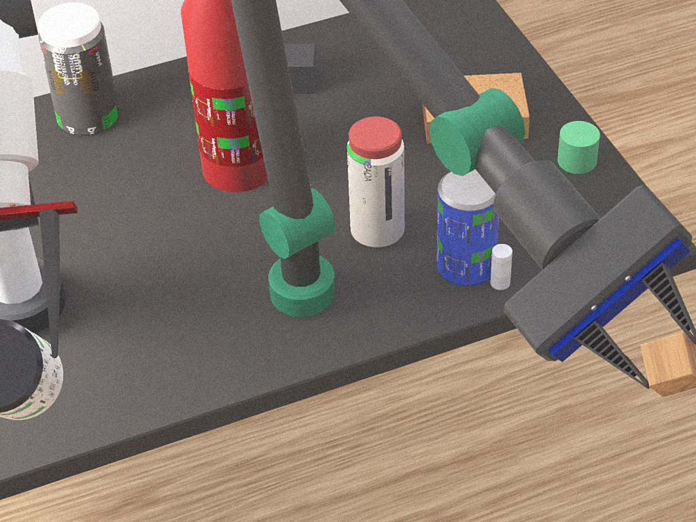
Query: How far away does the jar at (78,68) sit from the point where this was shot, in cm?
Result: 176.7
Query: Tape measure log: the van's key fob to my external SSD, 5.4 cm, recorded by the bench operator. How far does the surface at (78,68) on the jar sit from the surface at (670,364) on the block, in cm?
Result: 92.2
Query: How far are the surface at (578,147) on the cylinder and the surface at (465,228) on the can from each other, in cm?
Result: 23.5
